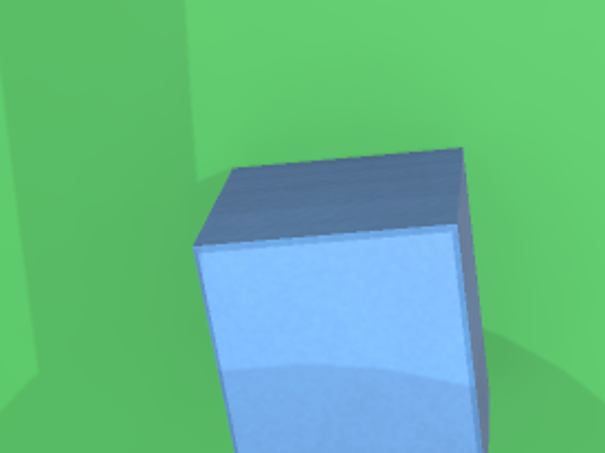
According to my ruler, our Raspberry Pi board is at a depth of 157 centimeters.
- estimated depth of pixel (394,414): 14 centimeters.
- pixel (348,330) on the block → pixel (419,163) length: 2 centimeters.
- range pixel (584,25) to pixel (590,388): 5 centimeters.
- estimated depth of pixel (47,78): 16 centimeters.
